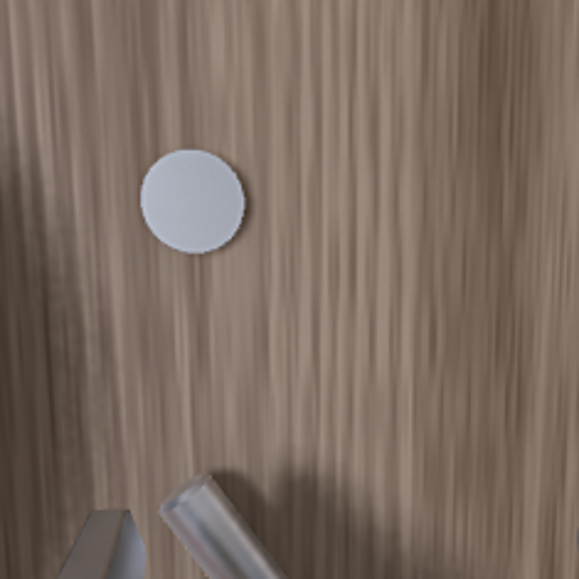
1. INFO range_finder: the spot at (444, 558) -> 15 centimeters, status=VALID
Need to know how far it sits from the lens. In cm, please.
15
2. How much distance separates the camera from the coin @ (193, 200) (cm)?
15
